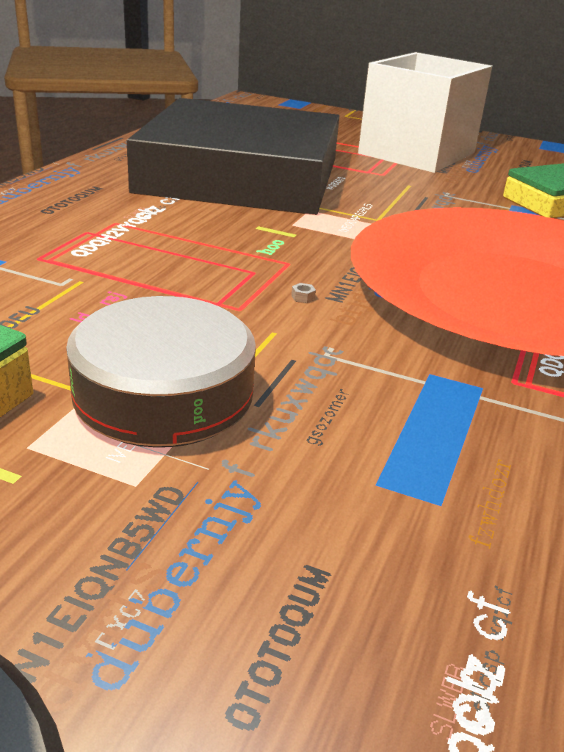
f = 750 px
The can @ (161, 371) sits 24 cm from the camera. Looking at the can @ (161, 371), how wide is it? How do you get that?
Depth = 24.0 cm, as given
Opposite edges: (69, 371), (253, 371)
Apparent size = 253 − 69 = 184 px
True size = depth × apparent size ÷ focal length = 24.0 × 184 ÷ 750 = 5.9 cm
